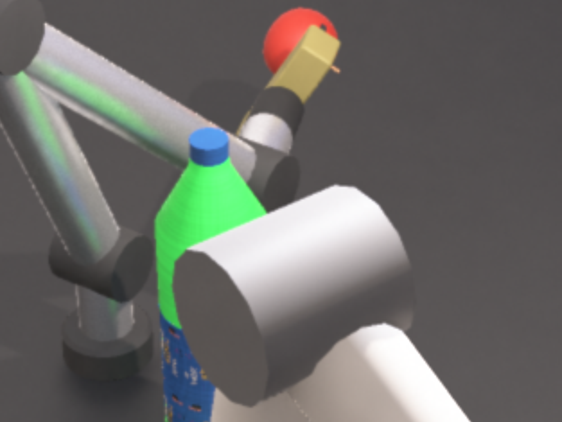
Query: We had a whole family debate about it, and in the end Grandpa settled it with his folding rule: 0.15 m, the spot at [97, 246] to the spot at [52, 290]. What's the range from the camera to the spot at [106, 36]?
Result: Approx. 1.62 m.
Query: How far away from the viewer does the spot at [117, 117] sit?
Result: Approx. 1.13 m.
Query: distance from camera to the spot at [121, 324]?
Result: Approx. 1.26 m.
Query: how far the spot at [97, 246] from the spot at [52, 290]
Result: 0.15 m.
